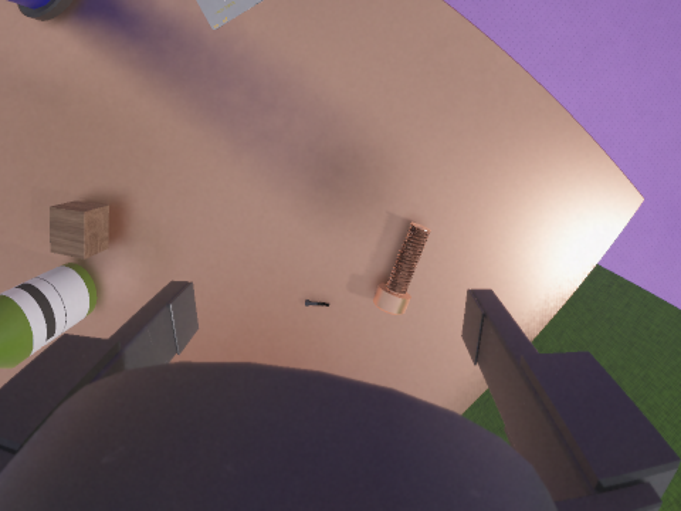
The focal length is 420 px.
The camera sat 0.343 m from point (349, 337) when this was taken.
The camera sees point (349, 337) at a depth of 0.343 m.
